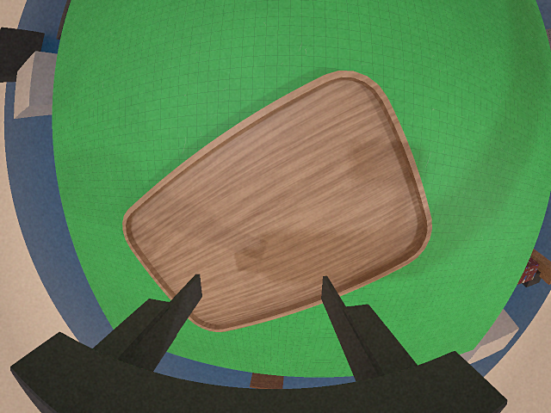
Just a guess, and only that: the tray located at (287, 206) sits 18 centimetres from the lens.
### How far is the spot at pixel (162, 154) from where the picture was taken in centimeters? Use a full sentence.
The distance from the camera to the spot at pixel (162, 154) is 17.1 centimetres.

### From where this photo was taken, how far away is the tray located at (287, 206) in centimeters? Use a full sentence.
The tray located at (287, 206) is at a depth of 17.2 centimetres.

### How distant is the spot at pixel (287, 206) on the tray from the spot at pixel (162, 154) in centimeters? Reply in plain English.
Straight-line distance, the spot at pixel (287, 206) on the tray to the spot at pixel (162, 154): 12 centimetres.

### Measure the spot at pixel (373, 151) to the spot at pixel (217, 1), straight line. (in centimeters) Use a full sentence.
A straight line from the spot at pixel (373, 151) to the spot at pixel (217, 1) would be 18.6 centimetres long.

